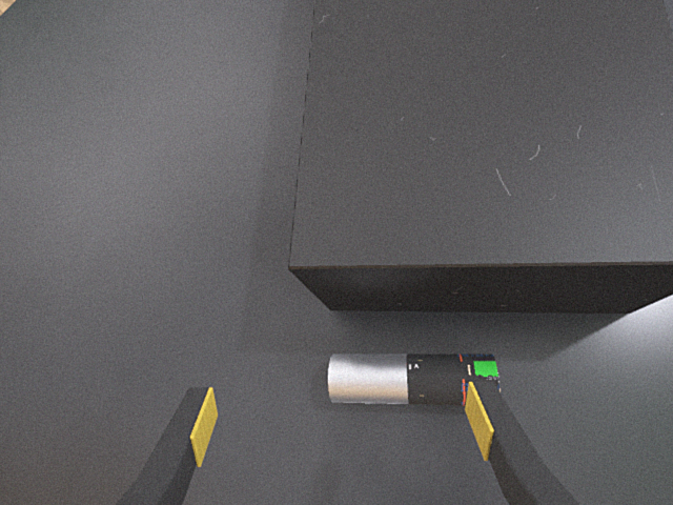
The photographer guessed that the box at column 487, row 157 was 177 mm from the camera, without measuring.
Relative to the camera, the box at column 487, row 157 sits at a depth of 140 mm.
